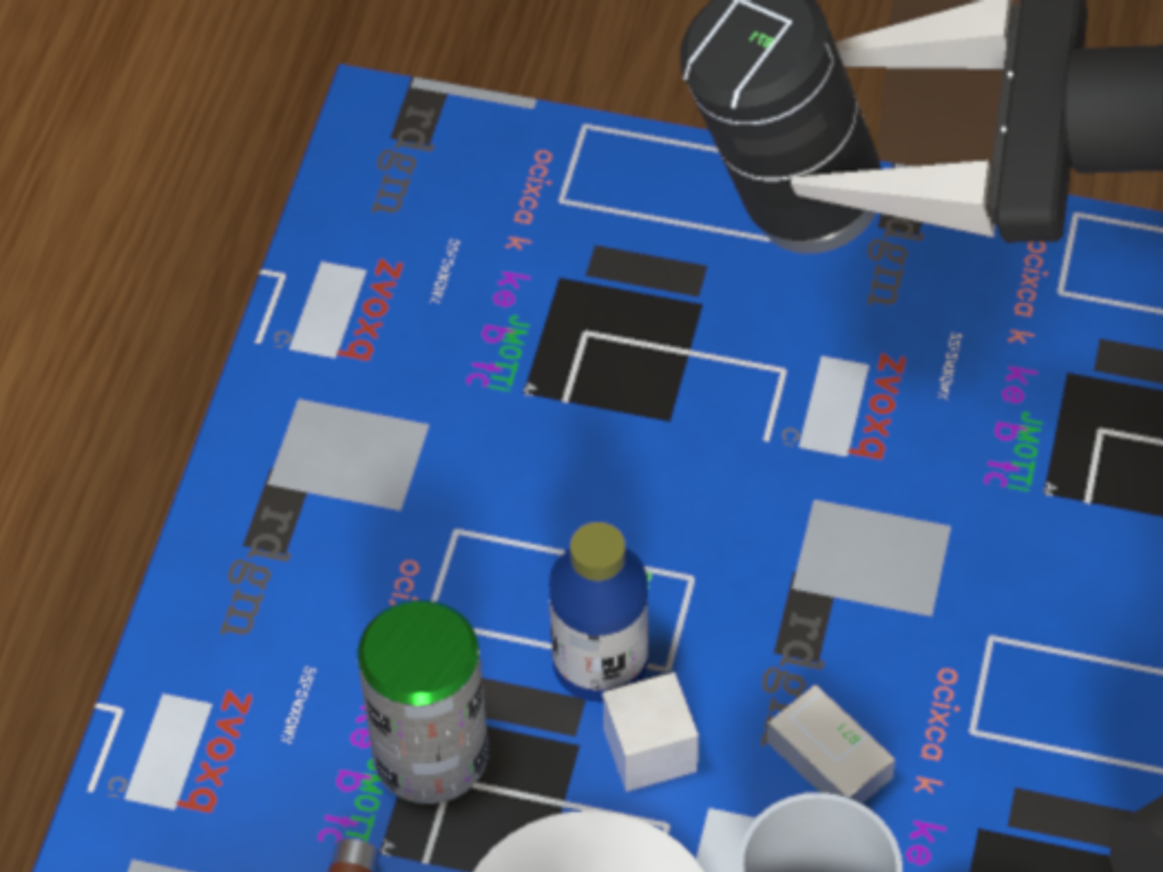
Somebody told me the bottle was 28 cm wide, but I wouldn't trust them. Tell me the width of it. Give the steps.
Distance ≈ 169.6 cm
Opposite edges: (551, 611), (646, 611)
Span in pixels = 646 - 551 = 95 px
Focal length ≈ 3040 px
Physical span = distance × span in pixels / focal length = 169.6 × 95 / 3040 = 5.3 cm
